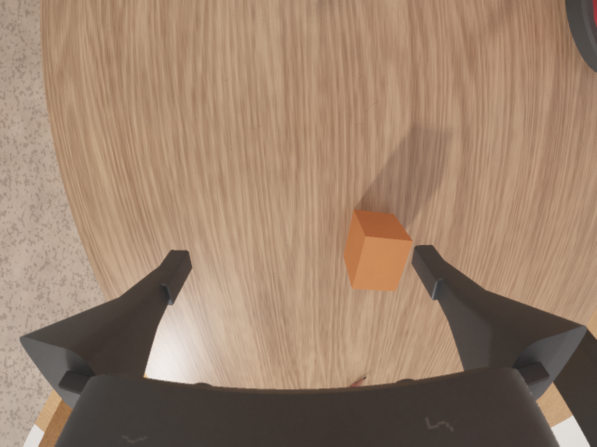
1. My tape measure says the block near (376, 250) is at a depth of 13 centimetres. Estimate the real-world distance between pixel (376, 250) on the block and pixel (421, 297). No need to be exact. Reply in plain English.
Straight line: 8 centimetres.
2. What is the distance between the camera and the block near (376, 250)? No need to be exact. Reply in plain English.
According to the information above, 13 centimetres.
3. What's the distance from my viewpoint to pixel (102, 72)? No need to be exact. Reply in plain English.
12 centimetres from the camera.
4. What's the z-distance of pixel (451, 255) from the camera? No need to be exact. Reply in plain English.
That's 17 centimetres.
